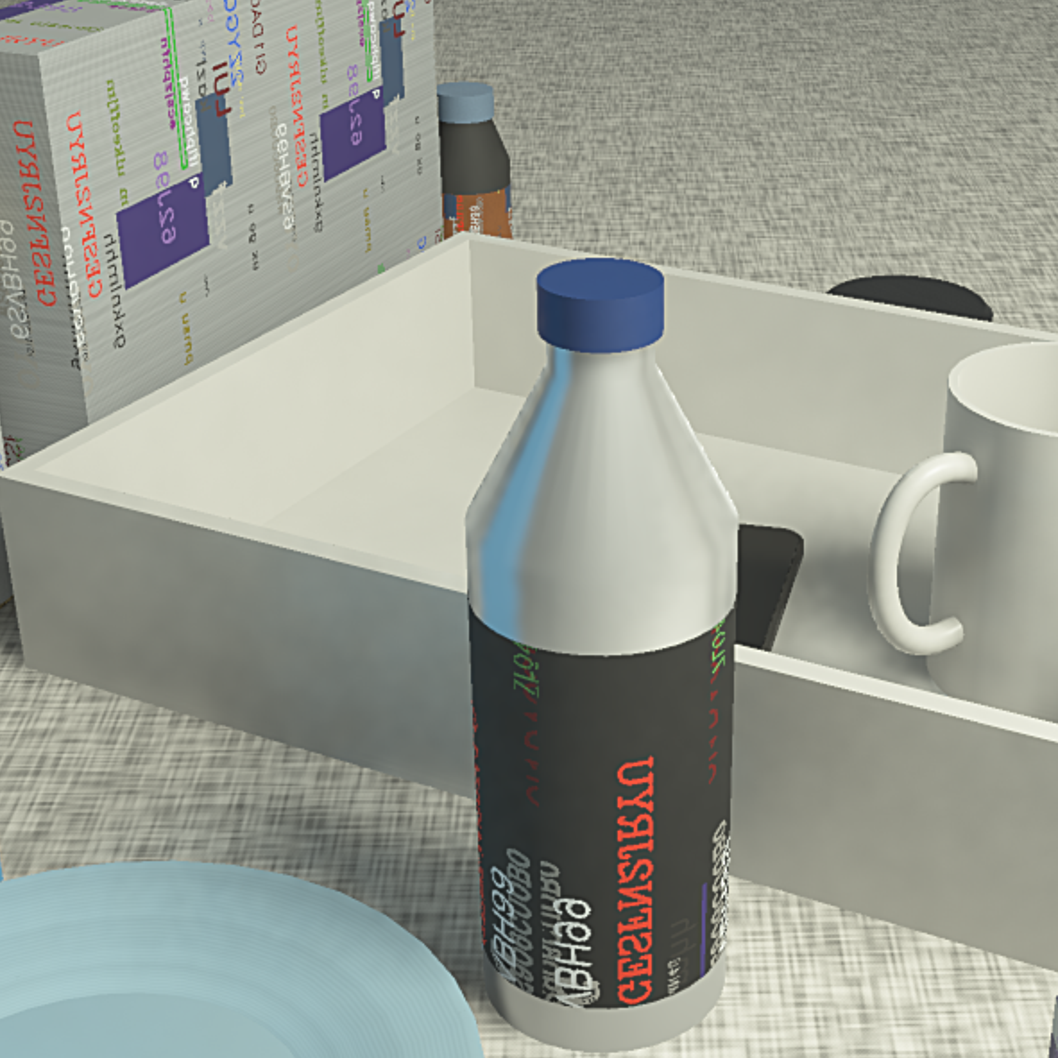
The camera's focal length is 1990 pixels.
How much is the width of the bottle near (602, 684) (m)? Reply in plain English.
I'd say 0.065 m.
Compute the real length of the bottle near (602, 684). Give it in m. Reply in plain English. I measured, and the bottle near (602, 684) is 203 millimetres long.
Using the given value, 0.203 m.
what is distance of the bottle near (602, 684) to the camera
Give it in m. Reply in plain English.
0.462 m from the camera.
